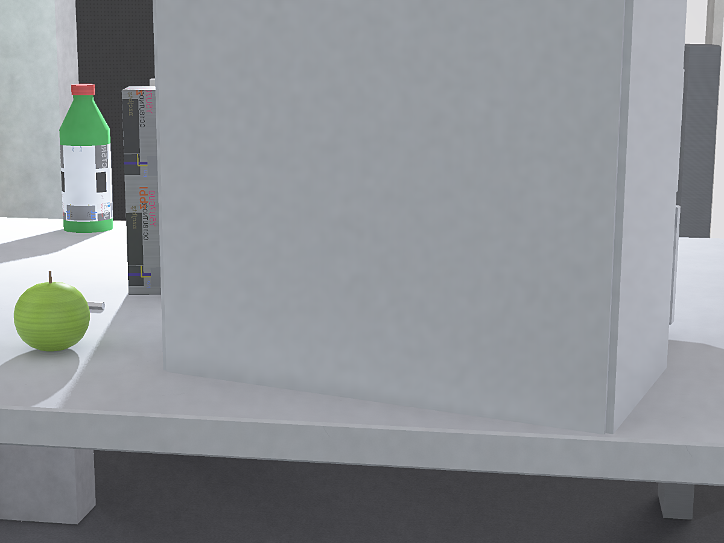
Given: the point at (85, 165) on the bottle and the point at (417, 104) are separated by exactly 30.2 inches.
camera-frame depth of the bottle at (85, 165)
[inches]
Around 56.9 inches

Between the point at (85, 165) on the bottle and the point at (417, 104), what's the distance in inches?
30.2 inches

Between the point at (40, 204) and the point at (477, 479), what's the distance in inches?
Around 45.6 inches

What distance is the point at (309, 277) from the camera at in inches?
Around 32.3 inches

